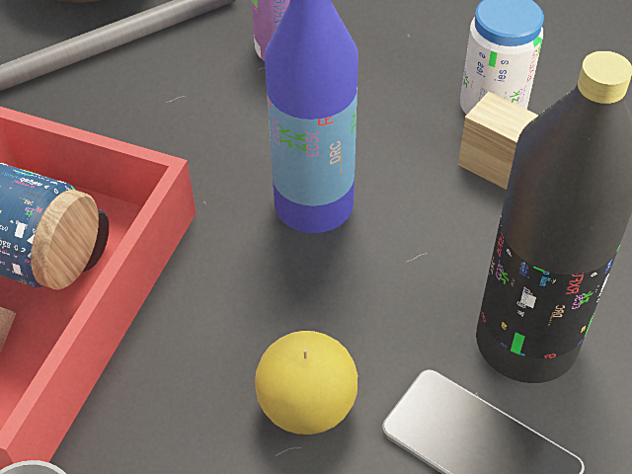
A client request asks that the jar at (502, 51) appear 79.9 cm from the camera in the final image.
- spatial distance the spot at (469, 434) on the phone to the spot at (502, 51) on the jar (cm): 36.1
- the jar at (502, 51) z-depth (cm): 92.6
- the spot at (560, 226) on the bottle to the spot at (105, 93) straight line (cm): 56
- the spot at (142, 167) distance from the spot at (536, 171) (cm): 38.9
